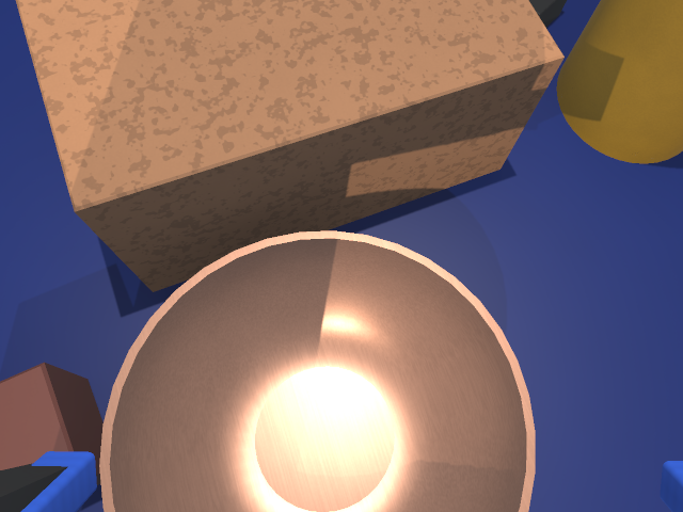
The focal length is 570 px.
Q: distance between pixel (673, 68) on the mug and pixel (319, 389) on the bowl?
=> 19cm
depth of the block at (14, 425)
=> 19cm
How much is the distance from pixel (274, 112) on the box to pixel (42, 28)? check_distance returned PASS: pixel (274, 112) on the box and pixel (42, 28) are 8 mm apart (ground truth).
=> I think there's been a mix-up: it looks like 8cm, not 8 mm.
